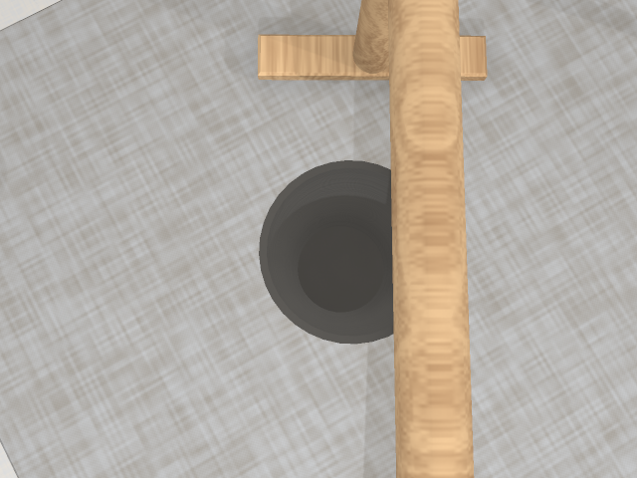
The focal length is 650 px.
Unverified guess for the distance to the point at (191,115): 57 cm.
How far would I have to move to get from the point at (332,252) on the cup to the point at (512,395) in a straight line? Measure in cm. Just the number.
19
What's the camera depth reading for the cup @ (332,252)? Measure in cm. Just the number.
33
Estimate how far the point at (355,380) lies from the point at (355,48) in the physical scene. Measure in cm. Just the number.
22
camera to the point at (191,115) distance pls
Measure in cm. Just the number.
46
